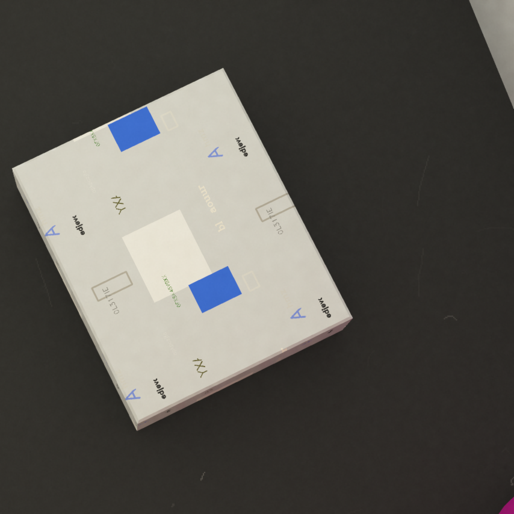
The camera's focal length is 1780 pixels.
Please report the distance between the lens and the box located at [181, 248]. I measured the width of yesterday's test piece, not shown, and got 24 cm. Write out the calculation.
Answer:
Actual span ≈ 7.2 cm
Endpoints: (73, 300), (288, 194)
Span in pixels = √((288 - 73)² + (300 - 194)²) = 240 px
Depth = focal length · actual span / span in pixels = 1780 · 7.2 / 240 = 53.4 cm
